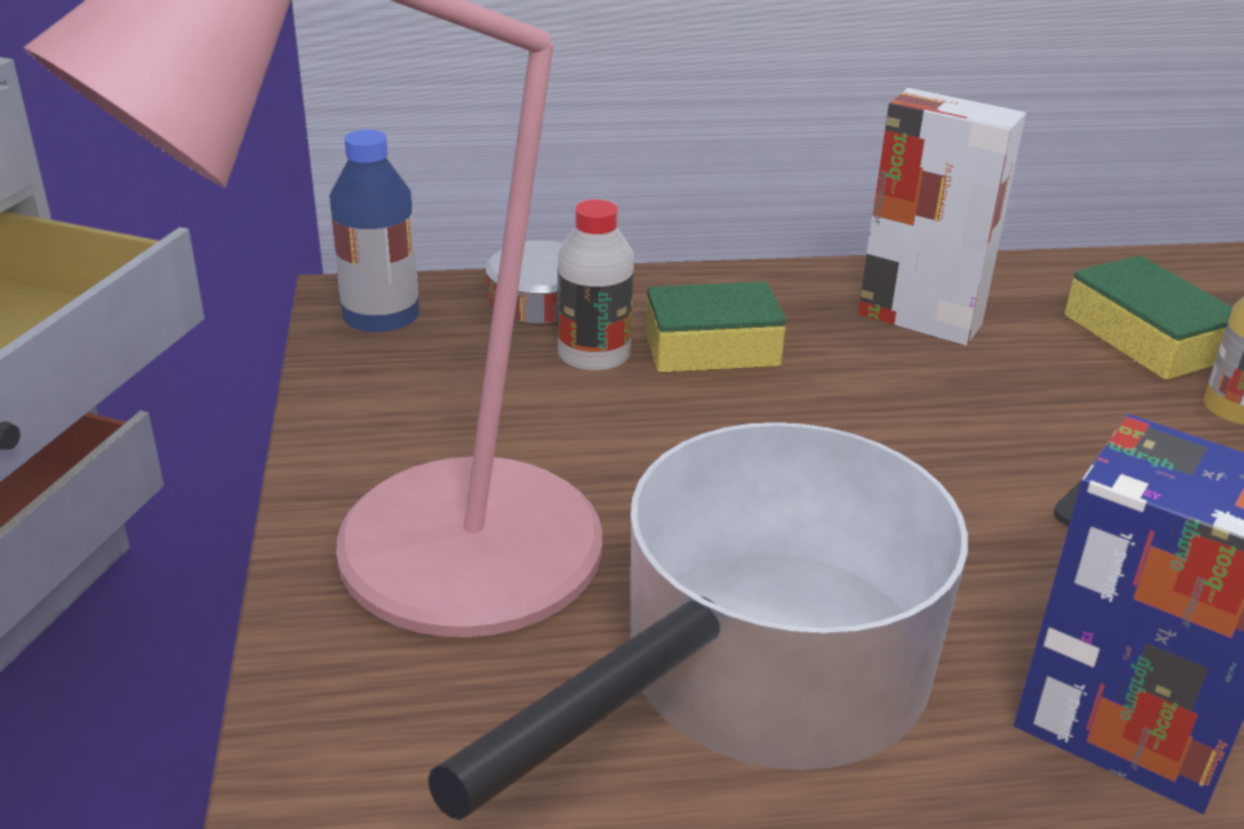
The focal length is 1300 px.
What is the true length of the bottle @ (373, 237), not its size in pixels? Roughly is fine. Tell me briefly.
Maybe 15 cm.

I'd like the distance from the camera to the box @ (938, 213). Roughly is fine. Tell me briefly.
Estimated at 95 cm.

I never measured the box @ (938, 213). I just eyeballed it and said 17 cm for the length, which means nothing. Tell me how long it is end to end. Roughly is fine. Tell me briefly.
About 18 cm, I think.

